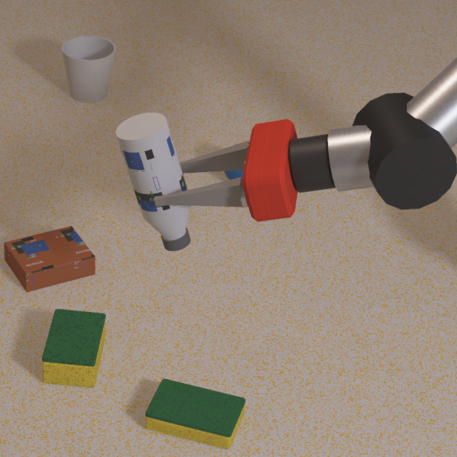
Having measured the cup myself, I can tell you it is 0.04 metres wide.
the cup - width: 0.04 metres.
